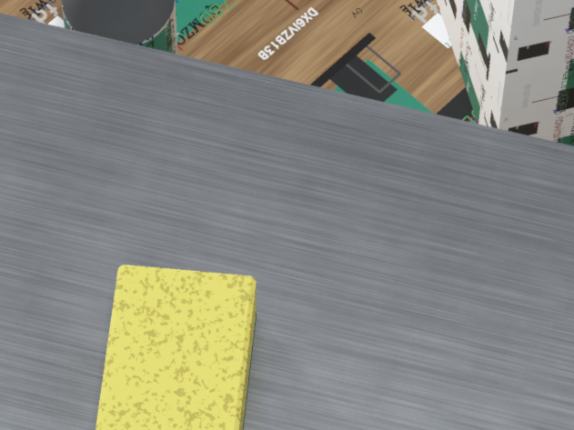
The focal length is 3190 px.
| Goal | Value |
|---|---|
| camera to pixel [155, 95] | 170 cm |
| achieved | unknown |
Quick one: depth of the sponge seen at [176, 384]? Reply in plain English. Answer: It's roughly 139 cm from the lens.
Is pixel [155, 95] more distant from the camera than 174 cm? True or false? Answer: False
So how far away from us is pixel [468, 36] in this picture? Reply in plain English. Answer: That's 184 cm.
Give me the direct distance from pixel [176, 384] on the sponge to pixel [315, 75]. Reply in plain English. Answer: That's roughly 53 cm.
